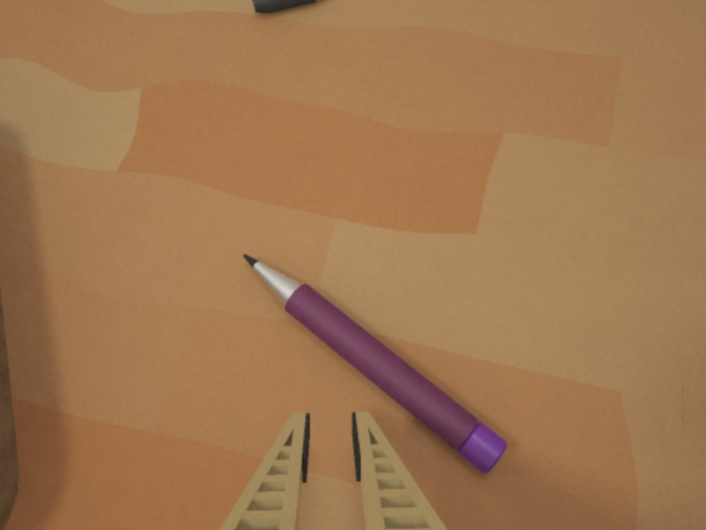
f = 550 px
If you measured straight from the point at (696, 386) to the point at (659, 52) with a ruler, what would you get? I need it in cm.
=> Approximately 15.2 cm.
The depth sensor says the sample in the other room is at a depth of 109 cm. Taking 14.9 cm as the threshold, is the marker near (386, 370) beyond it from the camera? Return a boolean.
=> True
